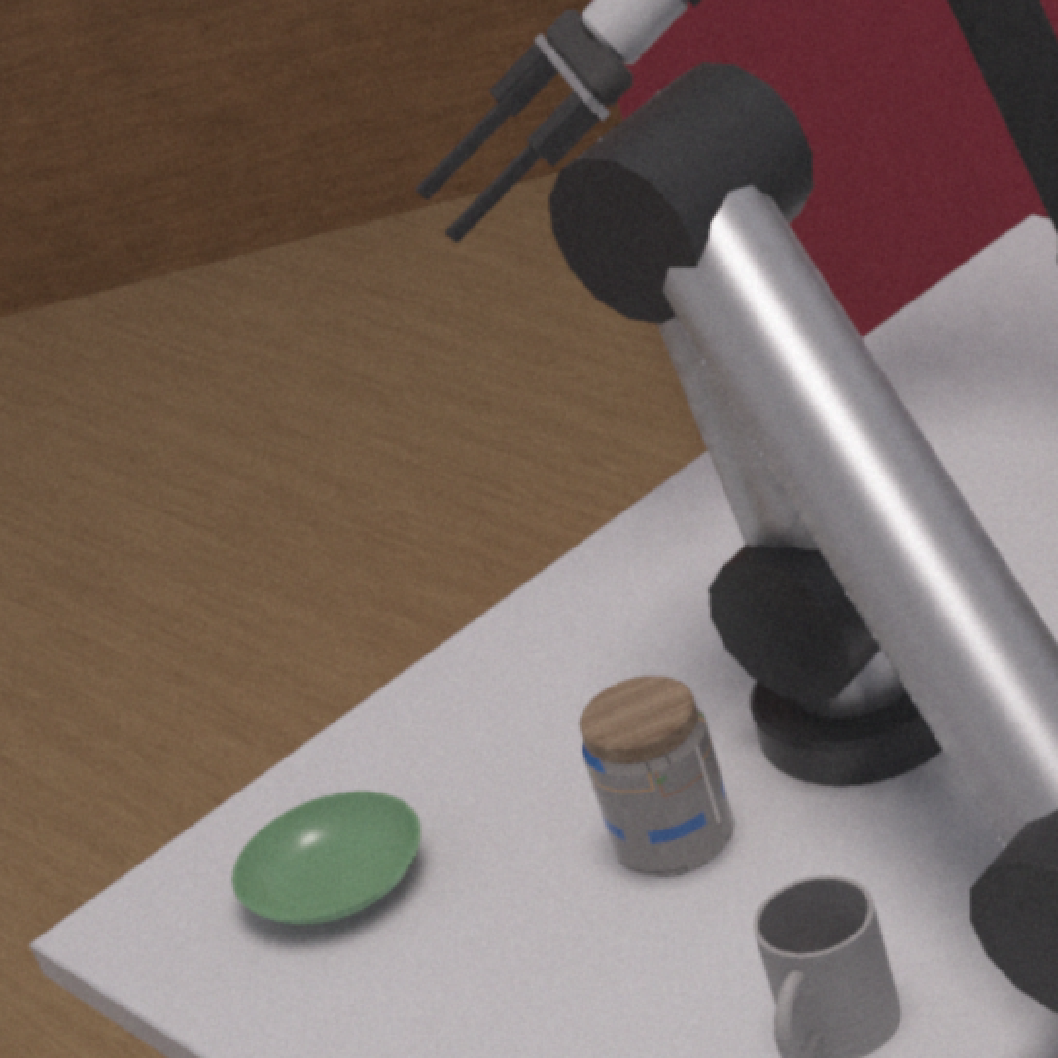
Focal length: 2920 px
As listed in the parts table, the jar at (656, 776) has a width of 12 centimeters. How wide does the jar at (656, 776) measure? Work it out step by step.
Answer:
Actual size ≈ 12.0 cm (as stated)
So the width is 12.0 cm.
